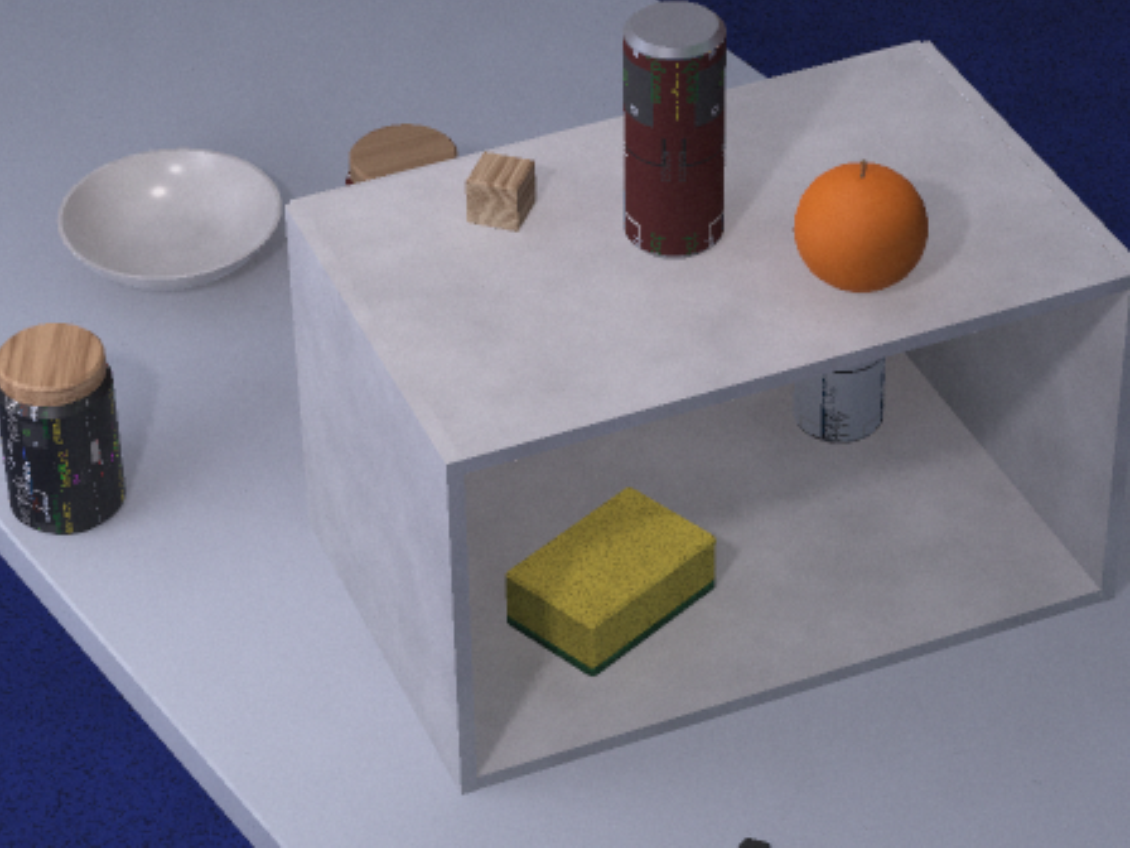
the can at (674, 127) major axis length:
0.5 feet
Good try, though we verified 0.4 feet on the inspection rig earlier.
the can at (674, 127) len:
0.4 feet
